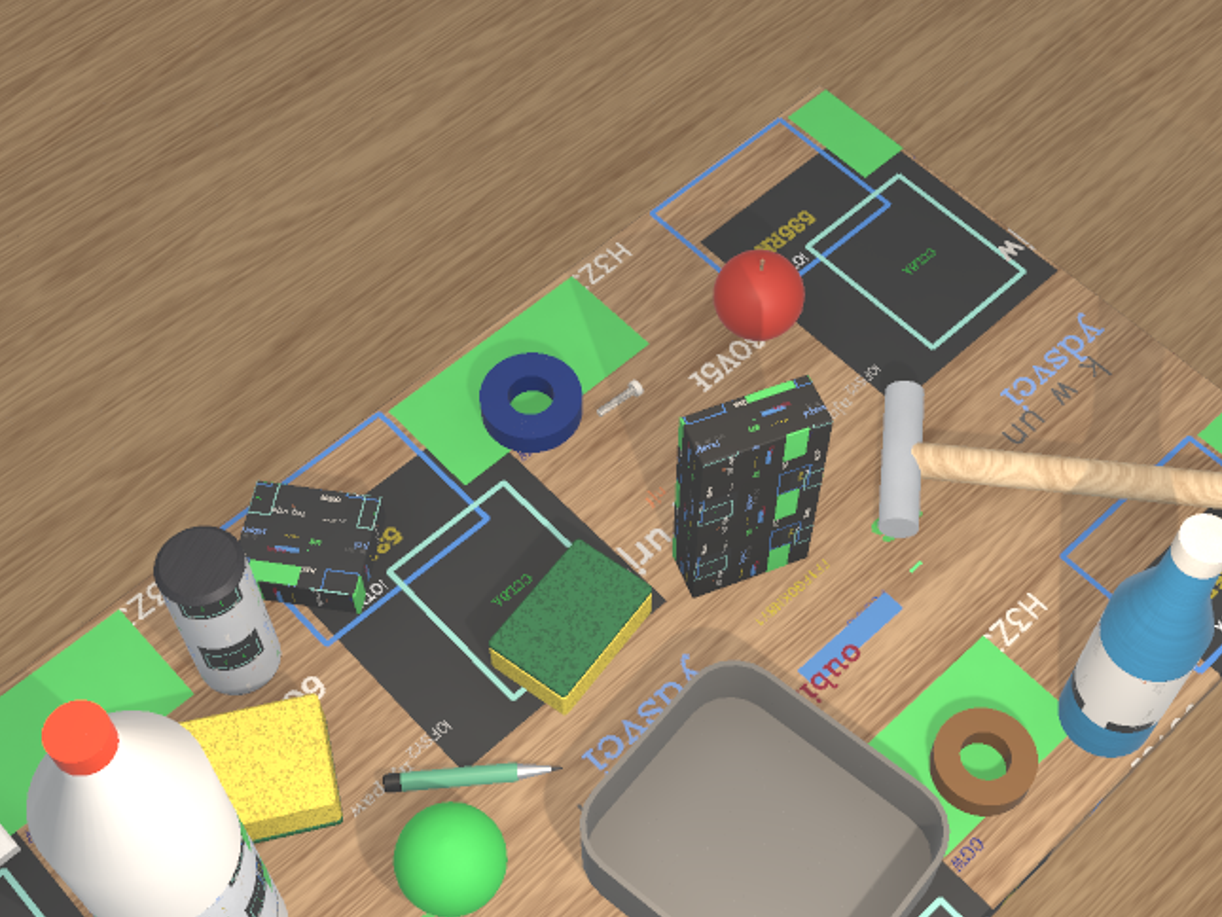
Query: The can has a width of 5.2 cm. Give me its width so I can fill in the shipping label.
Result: 5.2 cm
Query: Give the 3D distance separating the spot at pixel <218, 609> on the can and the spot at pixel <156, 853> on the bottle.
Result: ~22.5 cm
